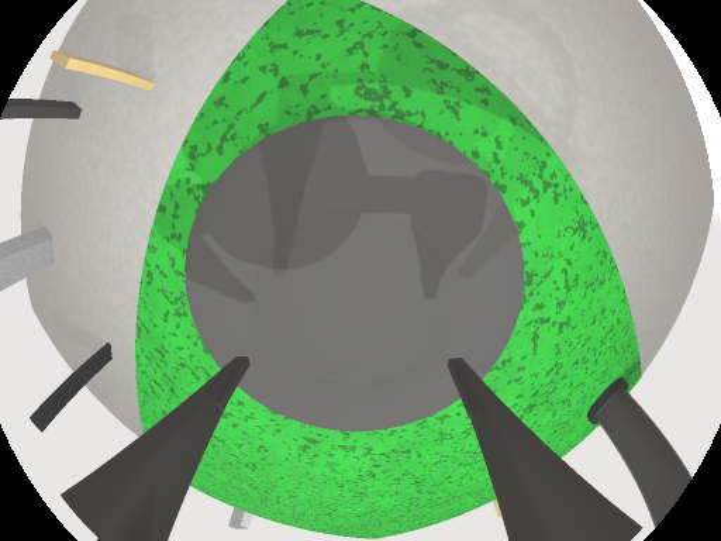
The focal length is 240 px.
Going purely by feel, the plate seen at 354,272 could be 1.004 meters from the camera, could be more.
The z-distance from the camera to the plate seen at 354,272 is 0.139 meters.
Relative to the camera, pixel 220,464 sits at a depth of 0.25 meters.
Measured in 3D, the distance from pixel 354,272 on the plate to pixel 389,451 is 0.208 meters.
